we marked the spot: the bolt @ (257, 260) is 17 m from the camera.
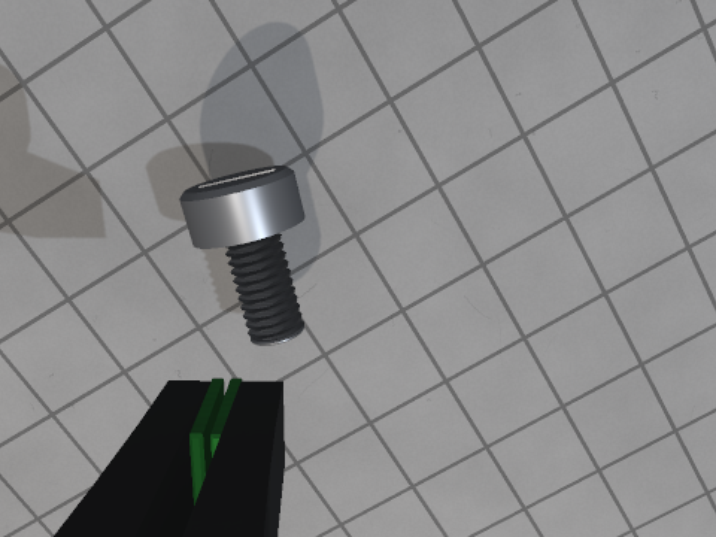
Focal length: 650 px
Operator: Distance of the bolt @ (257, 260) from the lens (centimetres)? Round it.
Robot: I think there's been a mix-up: it looks like 17 centimeters, not 17 m.
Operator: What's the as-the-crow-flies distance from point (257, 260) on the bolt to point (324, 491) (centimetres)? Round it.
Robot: Approximately 9 centimeters.
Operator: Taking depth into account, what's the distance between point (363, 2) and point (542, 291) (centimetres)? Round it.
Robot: Approximately 10 centimeters.
